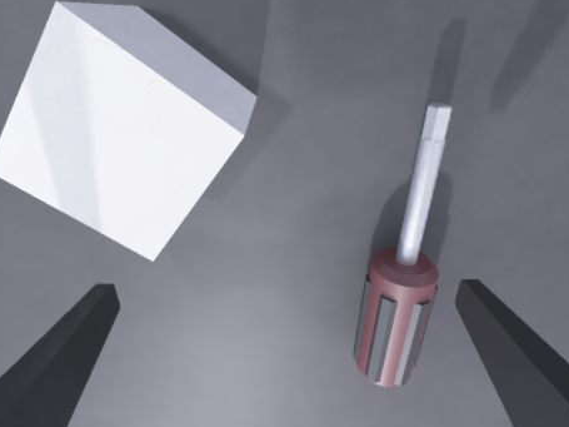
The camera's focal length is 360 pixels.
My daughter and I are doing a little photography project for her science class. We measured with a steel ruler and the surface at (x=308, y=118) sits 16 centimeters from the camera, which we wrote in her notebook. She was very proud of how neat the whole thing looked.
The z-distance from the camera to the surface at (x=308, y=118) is 16 centimeters.
